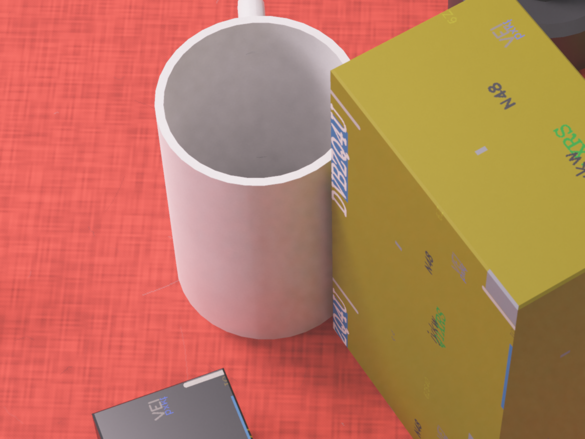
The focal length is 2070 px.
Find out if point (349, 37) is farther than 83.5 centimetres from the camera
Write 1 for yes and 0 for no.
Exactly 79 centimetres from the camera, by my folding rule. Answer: 0
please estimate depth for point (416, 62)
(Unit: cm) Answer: 59.3 centimetres
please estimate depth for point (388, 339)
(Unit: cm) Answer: 66.9 centimetres
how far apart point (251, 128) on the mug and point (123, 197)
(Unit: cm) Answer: 6.2 centimetres
